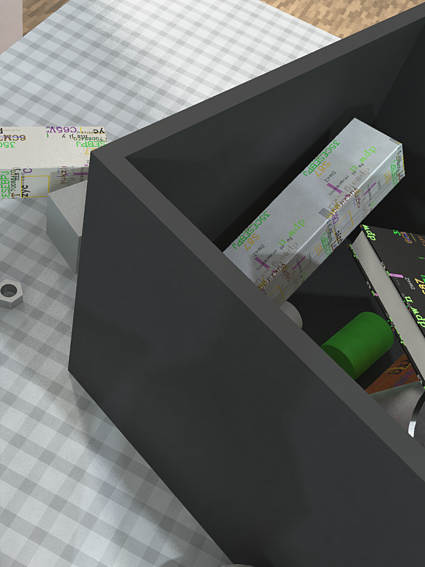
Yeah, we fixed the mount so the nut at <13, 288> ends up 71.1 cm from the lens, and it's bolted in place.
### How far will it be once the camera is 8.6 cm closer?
62.5 cm

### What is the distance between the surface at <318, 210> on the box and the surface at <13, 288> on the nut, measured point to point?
33.1 cm

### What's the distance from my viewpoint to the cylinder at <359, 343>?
71 cm

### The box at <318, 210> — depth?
61.3 cm

